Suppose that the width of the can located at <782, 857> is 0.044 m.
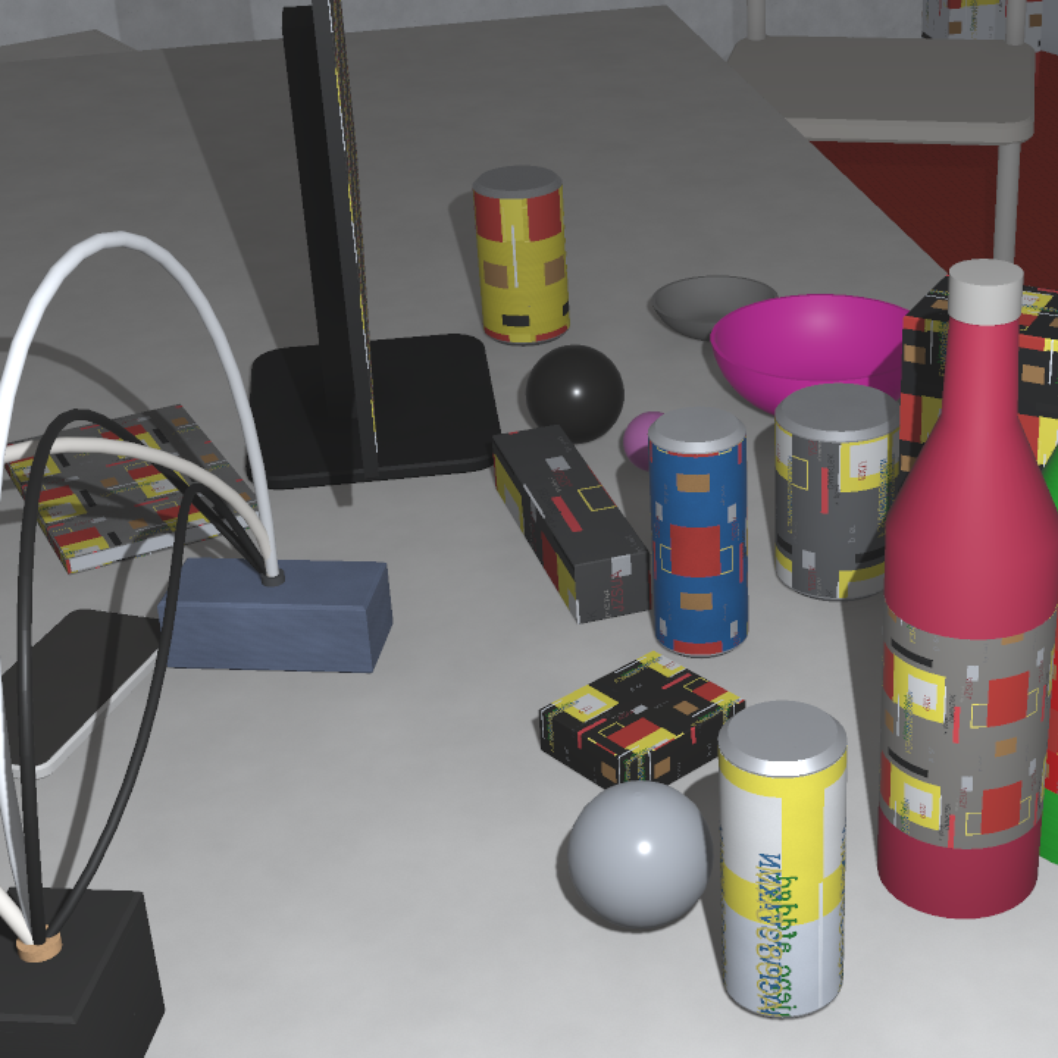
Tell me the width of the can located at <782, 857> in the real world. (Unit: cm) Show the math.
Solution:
Actual size ≈ 4.4 cm (given)
So the width is 4.4 cm.
